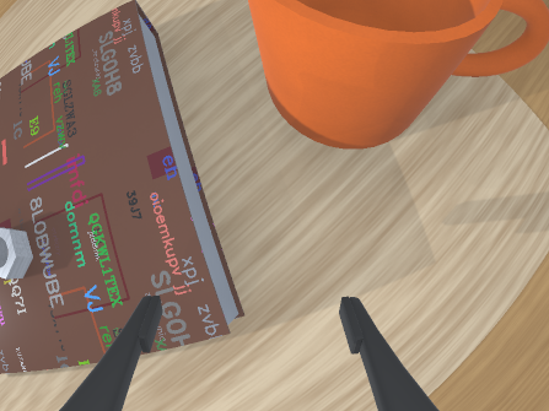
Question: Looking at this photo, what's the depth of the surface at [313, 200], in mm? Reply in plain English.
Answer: The surface at [313, 200] is at a depth of 135 mm.

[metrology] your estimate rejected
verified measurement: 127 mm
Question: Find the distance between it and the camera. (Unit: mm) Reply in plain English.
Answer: The surface at [313, 200] is at a depth of 127 mm.

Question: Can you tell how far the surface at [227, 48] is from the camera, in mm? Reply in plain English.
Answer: The distance between the lens and the surface at [227, 48] is 138 mm.

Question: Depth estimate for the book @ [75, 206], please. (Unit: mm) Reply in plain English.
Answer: Seen from the camera, the book @ [75, 206] lies at a depth of 104 mm.

